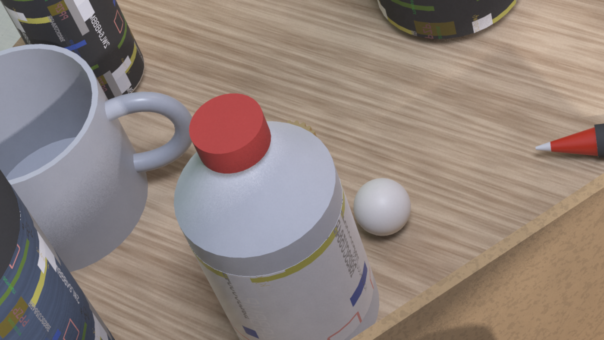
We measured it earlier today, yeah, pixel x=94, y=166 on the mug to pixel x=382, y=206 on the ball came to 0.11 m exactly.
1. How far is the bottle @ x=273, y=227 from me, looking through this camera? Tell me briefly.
Depth: 0.435 m.
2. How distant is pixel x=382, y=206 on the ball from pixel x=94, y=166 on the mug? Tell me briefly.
According to the information above, 0.11 m.
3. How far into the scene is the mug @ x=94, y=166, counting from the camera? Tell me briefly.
0.521 m from the camera.
